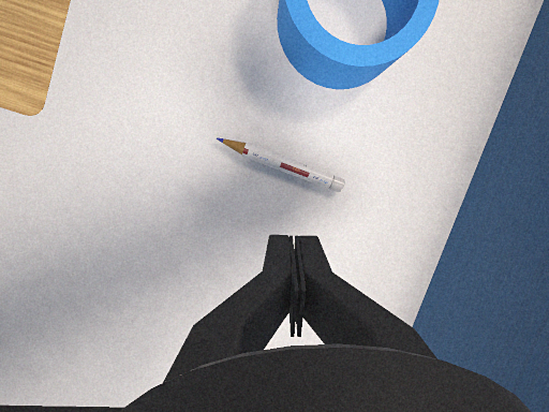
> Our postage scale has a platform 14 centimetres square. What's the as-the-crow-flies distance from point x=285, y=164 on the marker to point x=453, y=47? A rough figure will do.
17 centimetres.
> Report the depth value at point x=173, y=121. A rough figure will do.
22 centimetres.
